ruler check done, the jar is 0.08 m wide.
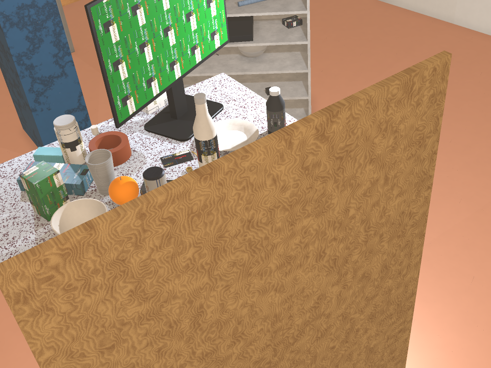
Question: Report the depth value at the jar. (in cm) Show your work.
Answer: Actual size ~ 8.0 cm (your figure)
Opposite edges: (59, 144), (81, 136)
Apparent size = sqrt((81 - 59)**2 + (144 - 136)**2) = 23 px
Focal length ~ 600 px
Distance from the camera = focal length * actual size / apparent size = 600 * 8.0 / 23 = 208.7 cm
